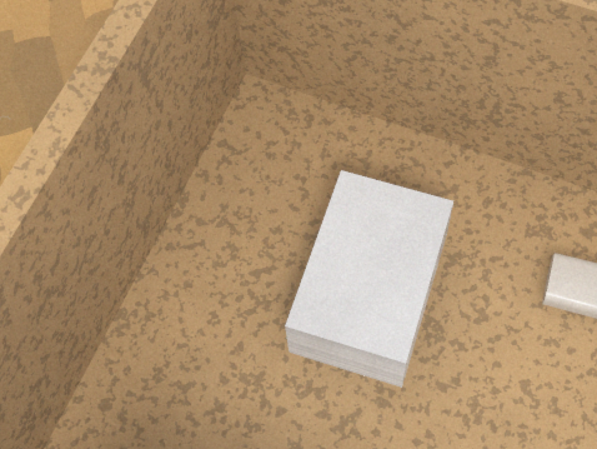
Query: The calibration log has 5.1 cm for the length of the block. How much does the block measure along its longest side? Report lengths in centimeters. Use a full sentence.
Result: The span of the block along its longest direction is 5.1 centimeters.
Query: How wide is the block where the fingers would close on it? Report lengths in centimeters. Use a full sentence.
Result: Width-wise, the block comes in at 3.3 centimeters.
